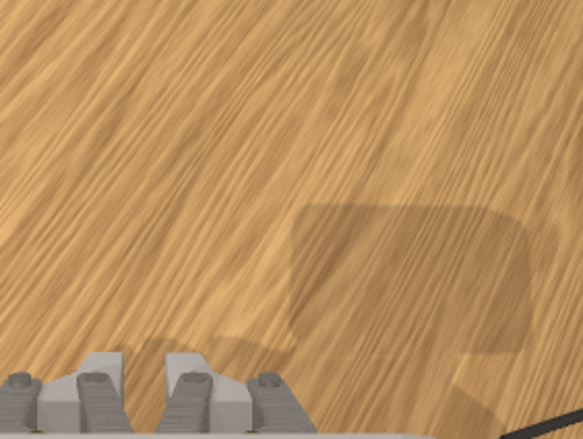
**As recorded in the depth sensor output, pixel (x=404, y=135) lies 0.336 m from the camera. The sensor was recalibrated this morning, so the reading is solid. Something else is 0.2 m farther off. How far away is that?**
0.536 m

